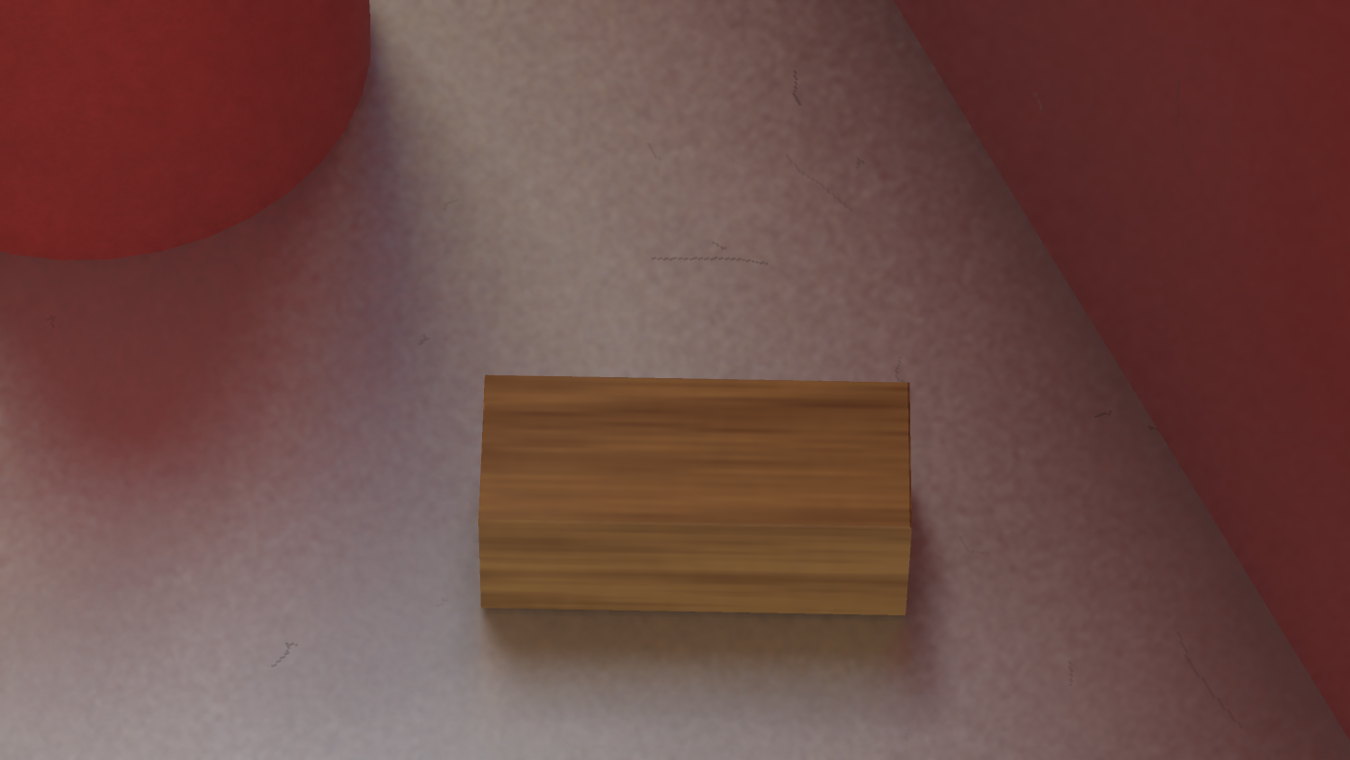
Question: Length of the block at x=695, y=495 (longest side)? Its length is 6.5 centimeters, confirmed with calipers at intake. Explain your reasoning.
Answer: Real size ~ 6.5 cm (from the question)
So the length is 6.5 cm.
